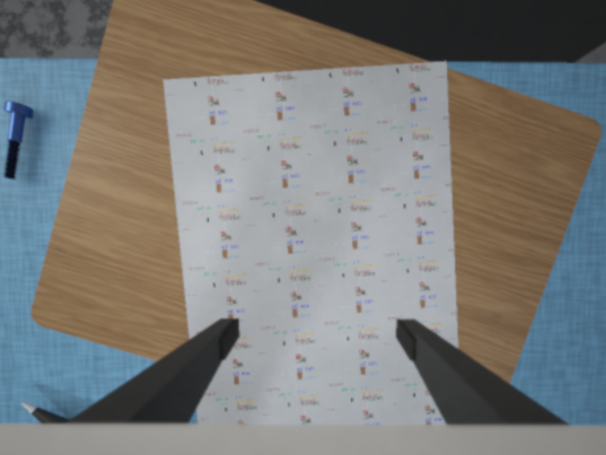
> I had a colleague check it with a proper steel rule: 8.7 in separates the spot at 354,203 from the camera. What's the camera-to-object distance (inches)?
8.7 in
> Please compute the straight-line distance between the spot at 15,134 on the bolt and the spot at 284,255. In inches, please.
Roughly 7.3 in
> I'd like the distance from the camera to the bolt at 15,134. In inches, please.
Roughly 8.7 in
